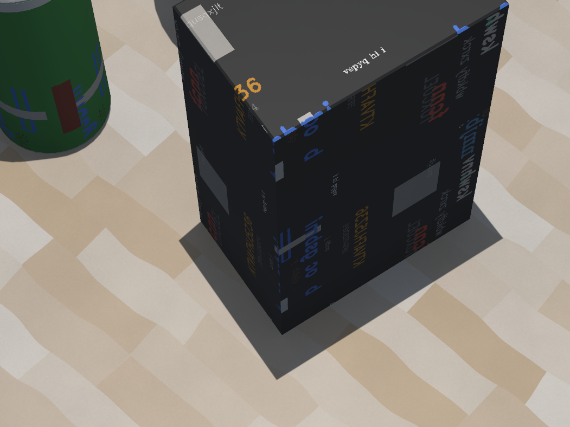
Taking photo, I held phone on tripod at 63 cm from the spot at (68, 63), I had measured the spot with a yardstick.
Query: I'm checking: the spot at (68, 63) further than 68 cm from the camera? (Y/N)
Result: N
